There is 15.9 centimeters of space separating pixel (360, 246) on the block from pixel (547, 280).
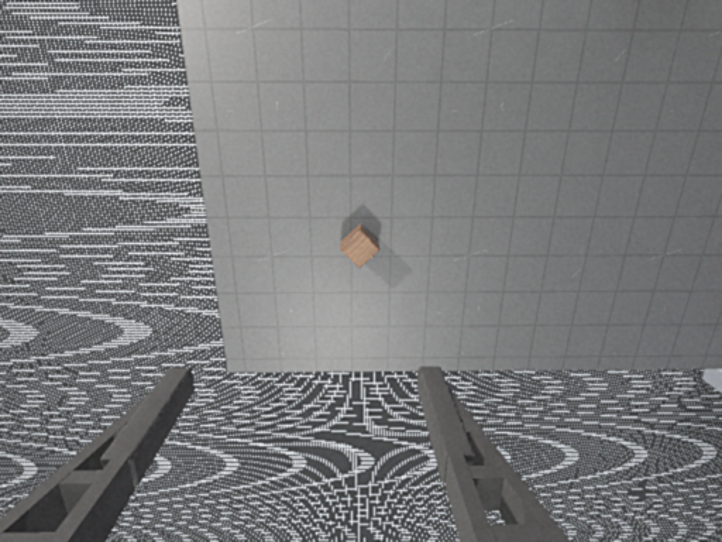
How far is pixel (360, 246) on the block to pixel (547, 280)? 15.9 centimeters.
